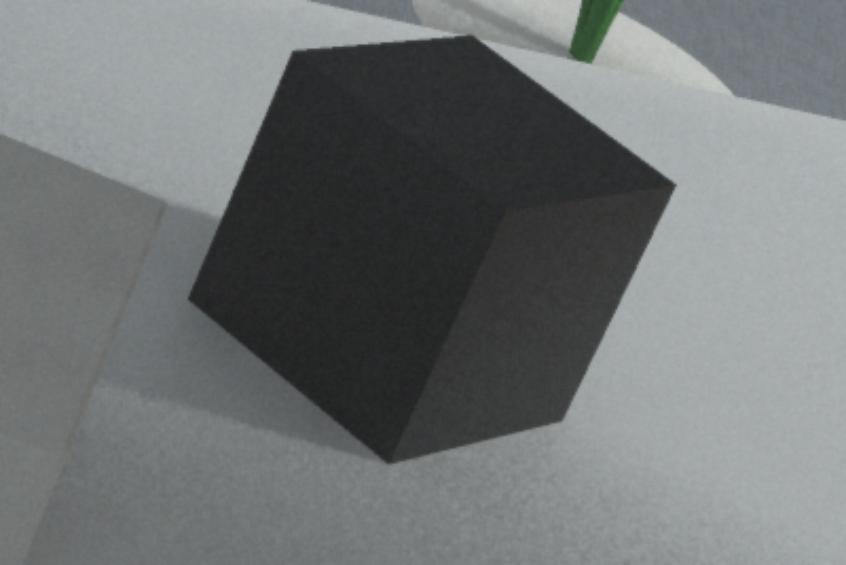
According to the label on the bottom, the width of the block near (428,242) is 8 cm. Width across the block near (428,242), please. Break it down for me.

True size = 8.0 cm (from the question)
There's nothing to calculate: the width is 8.0 cm.
